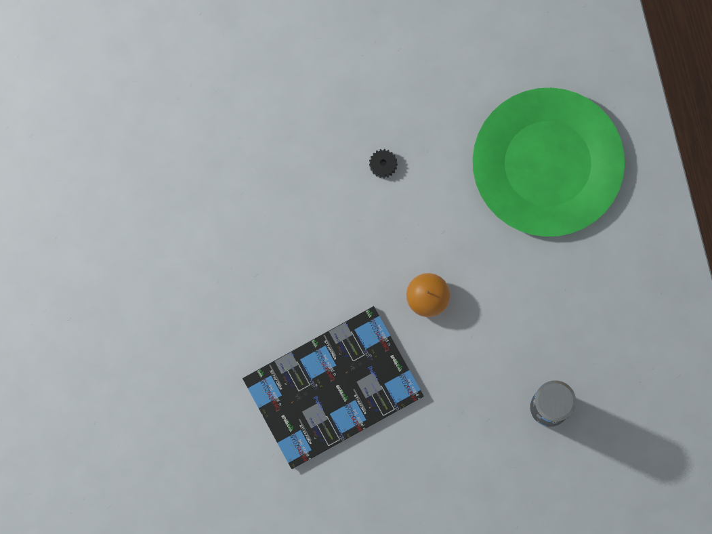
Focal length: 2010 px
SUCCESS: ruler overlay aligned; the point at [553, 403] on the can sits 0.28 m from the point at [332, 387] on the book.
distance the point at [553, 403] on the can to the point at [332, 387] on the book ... 0.28 m.
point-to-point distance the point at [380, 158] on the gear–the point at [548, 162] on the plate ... 0.21 m.
